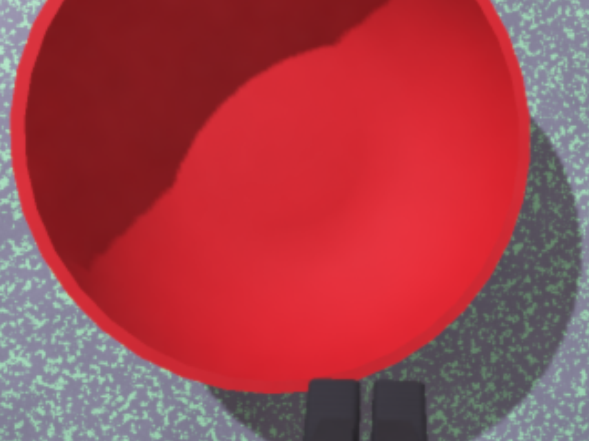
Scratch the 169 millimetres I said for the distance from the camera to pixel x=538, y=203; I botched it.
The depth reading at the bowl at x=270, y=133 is 185 millimetres.
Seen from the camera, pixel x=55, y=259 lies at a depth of 152 millimetres.
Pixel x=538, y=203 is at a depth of 195 millimetres.
